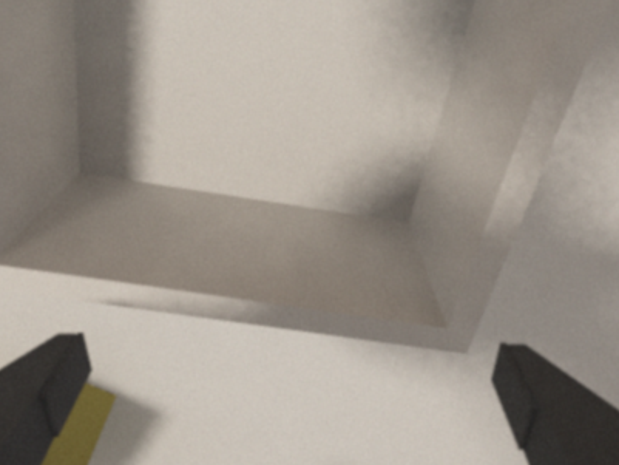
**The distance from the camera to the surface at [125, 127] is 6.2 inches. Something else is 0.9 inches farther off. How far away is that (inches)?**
That would be 7.1 inches.

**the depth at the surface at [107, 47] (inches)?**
5.7 inches from the camera.

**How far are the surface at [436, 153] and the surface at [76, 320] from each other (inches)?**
5.8 inches

